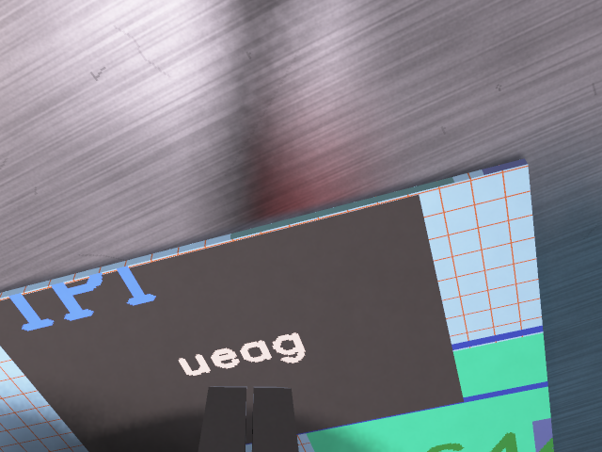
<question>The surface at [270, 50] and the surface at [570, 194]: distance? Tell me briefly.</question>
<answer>Close to 94 millimetres.</answer>
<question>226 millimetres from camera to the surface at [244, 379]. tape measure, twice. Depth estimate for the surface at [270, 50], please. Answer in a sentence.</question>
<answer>The camera is 157 millimetres from the surface at [270, 50].</answer>
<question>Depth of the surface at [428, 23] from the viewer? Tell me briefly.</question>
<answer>Depth: 155 millimetres.</answer>
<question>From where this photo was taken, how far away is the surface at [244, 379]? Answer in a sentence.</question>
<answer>The stated value is 226 millimetres.</answer>
